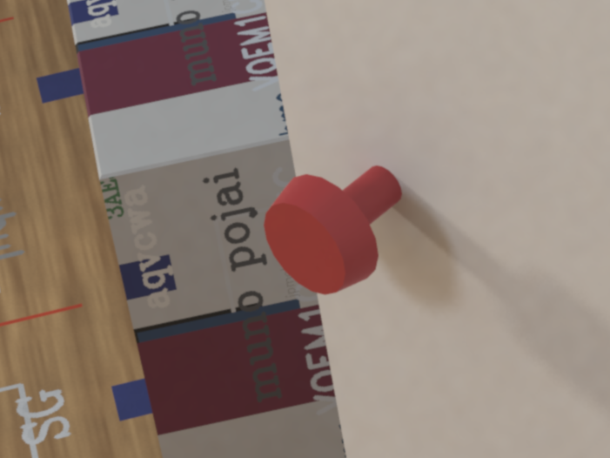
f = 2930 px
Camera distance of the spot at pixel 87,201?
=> 41.5 in
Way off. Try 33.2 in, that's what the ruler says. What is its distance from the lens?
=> 33.2 in
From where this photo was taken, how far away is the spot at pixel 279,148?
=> 25.3 in
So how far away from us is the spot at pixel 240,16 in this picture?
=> 27 in
